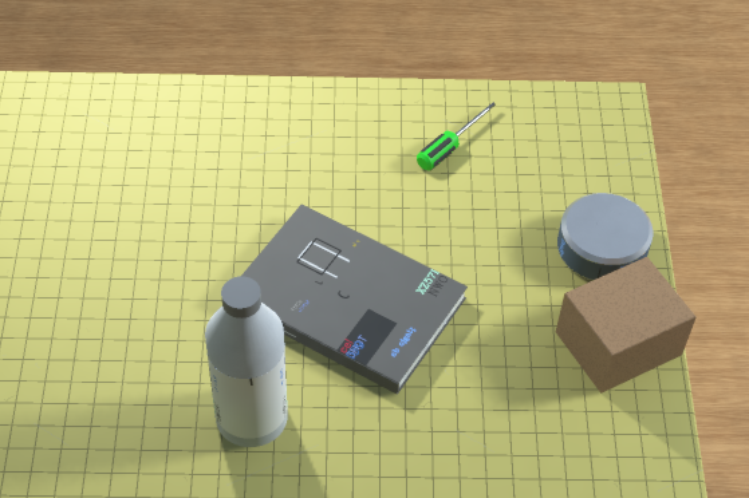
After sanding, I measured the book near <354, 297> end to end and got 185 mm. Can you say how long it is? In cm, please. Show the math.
Physical span = 18.5 cm (your figure)
There's nothing to calculate: the length is 18.5 cm.
